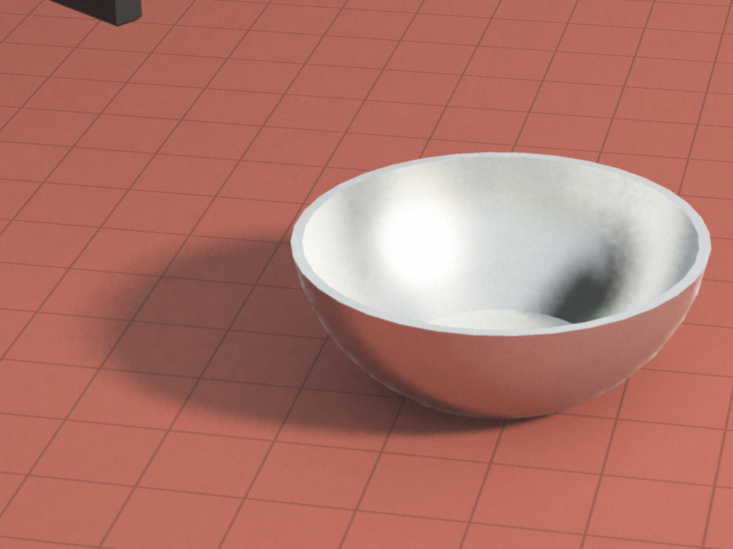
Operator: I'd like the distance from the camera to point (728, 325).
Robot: 67.2 cm
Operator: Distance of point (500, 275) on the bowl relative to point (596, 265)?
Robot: 2.7 cm
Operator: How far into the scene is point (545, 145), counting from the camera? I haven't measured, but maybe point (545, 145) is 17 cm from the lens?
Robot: 78.4 cm
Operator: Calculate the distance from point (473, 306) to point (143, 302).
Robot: 9.4 cm
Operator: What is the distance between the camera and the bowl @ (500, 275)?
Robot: 67.7 cm
